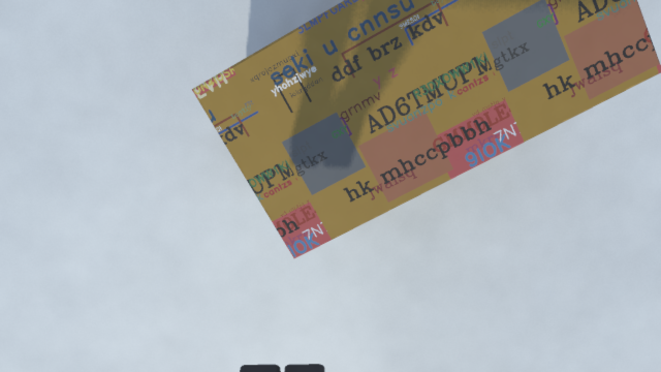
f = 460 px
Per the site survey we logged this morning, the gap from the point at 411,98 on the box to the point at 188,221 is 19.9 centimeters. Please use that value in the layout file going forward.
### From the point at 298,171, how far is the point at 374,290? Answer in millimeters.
167 mm

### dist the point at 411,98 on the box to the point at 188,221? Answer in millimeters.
199 mm

